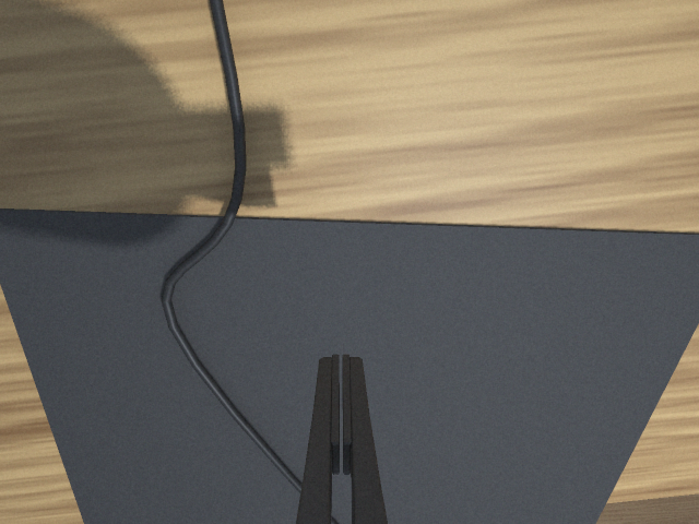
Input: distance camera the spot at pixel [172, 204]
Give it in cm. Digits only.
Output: 18.1
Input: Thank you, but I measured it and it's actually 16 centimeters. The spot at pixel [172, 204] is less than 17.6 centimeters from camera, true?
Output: Yes
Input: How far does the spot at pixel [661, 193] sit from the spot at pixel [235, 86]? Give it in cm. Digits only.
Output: 15.8
